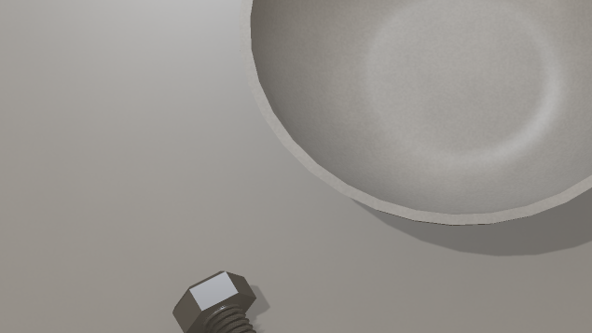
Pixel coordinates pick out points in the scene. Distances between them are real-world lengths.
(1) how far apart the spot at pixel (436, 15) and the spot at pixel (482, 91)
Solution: about 2.7 cm
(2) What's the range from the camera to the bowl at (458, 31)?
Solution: about 95.8 cm
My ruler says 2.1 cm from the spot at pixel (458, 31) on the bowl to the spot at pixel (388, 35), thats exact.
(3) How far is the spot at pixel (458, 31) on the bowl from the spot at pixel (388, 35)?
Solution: 2.1 cm
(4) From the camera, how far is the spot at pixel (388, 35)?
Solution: about 103.9 cm
